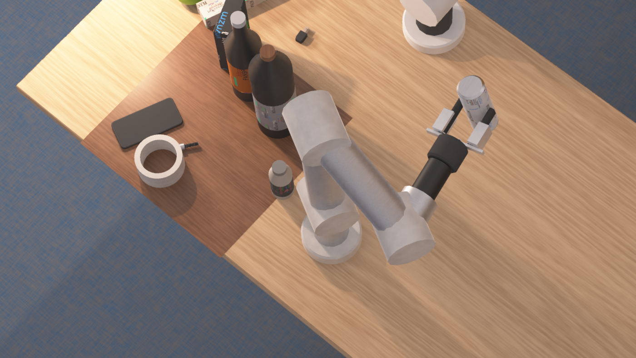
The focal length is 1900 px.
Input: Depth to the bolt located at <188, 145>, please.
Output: Around 3.95 meters.
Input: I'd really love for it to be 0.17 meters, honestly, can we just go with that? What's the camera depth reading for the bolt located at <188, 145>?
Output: Around 3.95 meters.
